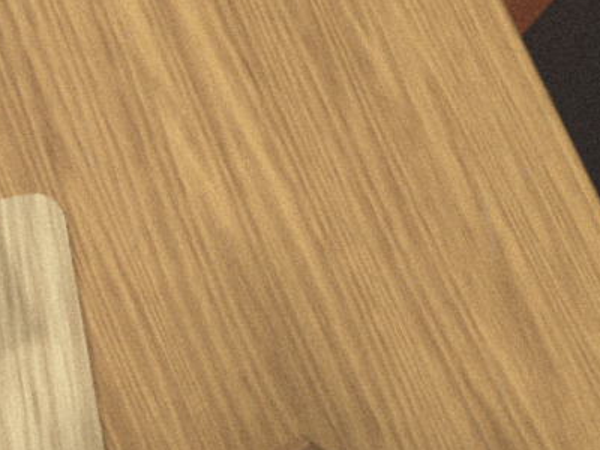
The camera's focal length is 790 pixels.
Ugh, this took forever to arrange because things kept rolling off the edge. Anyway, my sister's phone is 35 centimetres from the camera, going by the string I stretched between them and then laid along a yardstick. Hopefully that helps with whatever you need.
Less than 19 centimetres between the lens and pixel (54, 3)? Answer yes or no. No.
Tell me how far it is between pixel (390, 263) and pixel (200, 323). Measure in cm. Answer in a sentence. Measured point to point, pixel (390, 263) and pixel (200, 323) are 6.9 centimetres apart.
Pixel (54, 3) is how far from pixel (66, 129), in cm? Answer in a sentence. From pixel (66, 129) to pixel (54, 3) it is 4.6 centimetres.
